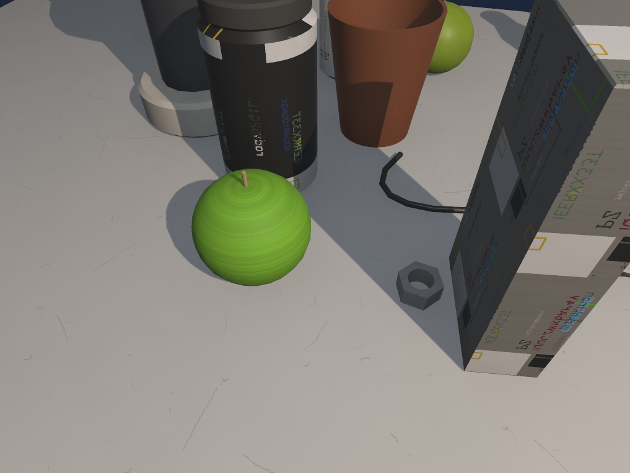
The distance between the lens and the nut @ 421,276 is 292 millimetres.
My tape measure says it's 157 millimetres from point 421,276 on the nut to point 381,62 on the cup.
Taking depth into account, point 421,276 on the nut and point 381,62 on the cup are 157 millimetres apart.
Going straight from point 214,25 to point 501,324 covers 222 millimetres.
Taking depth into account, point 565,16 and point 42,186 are 369 millimetres apart.
